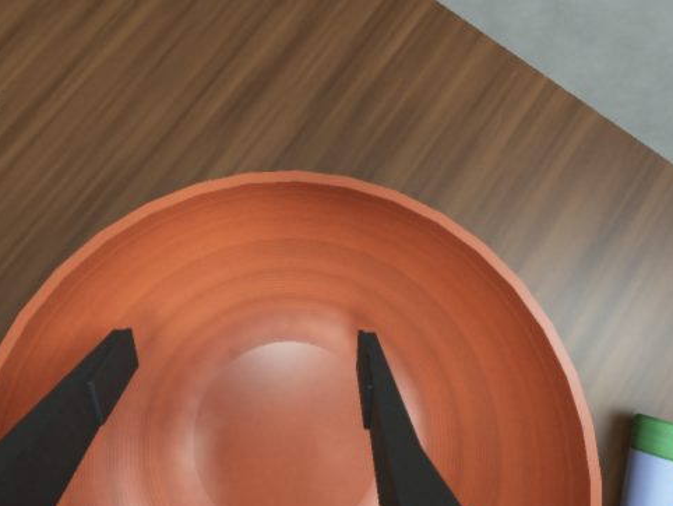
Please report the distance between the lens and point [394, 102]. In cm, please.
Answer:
17.5 cm
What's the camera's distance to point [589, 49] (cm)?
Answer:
55 cm
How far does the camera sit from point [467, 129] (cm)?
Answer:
17.7 cm
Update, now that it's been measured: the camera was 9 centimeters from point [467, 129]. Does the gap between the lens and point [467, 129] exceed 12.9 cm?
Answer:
no
